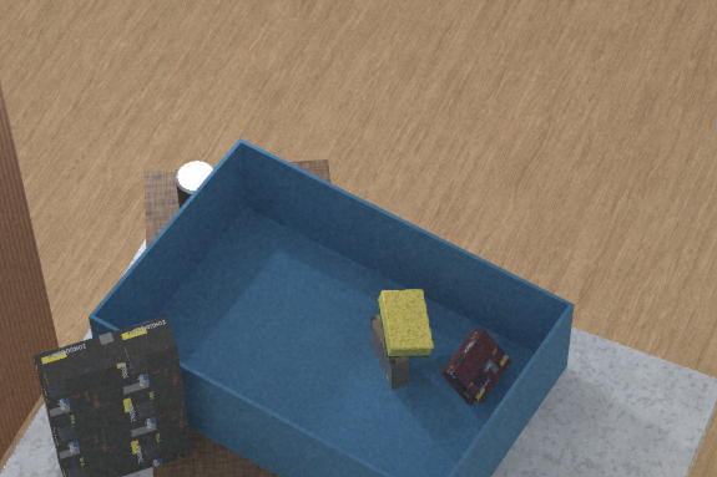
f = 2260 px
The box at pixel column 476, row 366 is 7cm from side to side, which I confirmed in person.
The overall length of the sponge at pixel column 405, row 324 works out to 9cm.
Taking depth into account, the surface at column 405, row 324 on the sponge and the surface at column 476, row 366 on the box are 11cm apart.
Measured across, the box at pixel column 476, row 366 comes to 7cm.
